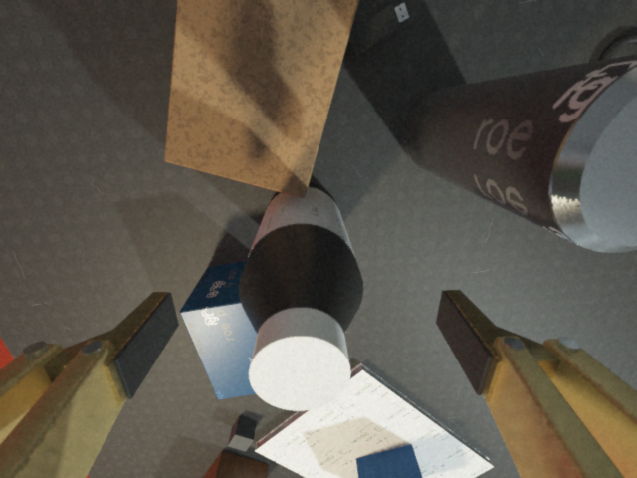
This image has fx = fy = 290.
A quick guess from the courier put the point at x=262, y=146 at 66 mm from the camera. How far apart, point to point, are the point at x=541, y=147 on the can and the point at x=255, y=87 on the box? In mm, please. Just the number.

112

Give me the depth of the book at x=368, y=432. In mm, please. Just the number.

303

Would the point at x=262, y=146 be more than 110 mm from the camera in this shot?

yes

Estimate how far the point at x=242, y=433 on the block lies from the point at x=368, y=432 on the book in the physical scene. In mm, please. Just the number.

128

